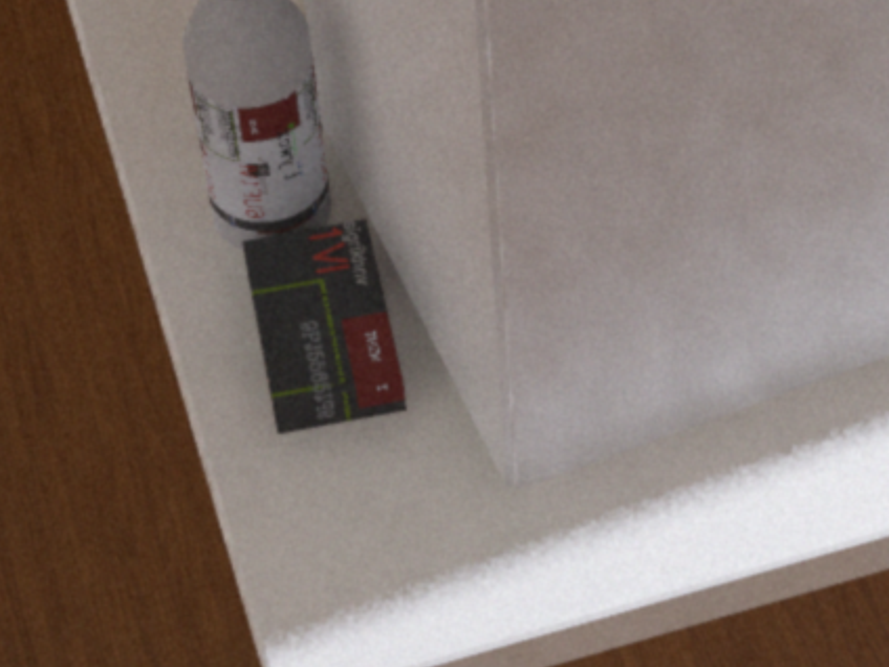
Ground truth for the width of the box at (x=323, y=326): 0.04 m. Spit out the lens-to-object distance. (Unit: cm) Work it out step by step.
Actual size ≈ 4.0 cm (given)
Edges: (261, 337), (387, 313)
Size in the image = √((387 - 261)² + (337 - 313)²) = 128 px
Focal length ≈ 2860 px
Depth = focal length · actual size / size in the image = 2860 · 4.0 / 128 = 89.4 cm
